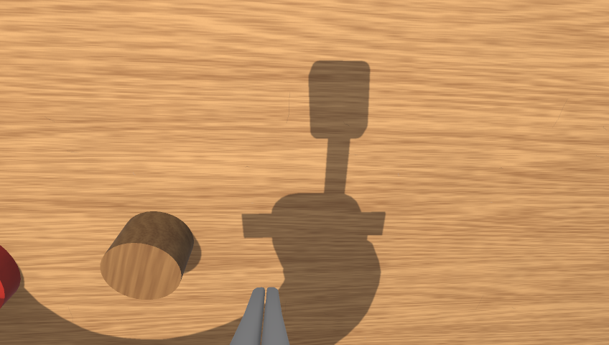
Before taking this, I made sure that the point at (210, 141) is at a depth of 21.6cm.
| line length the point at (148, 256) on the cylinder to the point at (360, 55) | 19.2cm |
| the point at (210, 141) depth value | 21.6cm |
